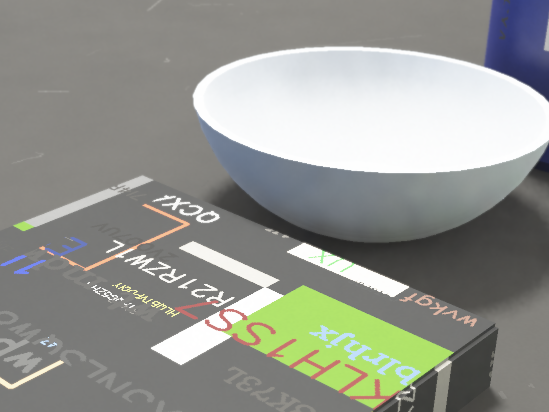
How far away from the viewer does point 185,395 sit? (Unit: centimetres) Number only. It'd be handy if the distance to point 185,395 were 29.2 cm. 24
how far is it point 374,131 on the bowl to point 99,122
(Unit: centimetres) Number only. 10.7
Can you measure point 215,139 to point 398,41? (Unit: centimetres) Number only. 23
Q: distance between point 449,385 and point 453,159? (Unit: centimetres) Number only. 13.7
